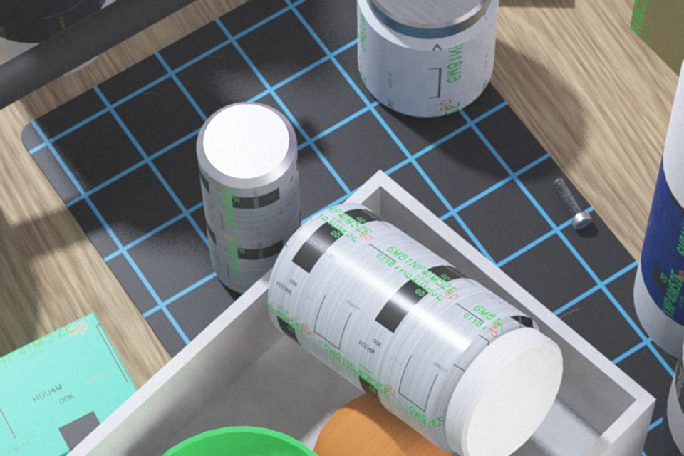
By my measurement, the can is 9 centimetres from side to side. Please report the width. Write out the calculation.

True span = 9.0 cm (your figure)
Answer: 9.0 cm
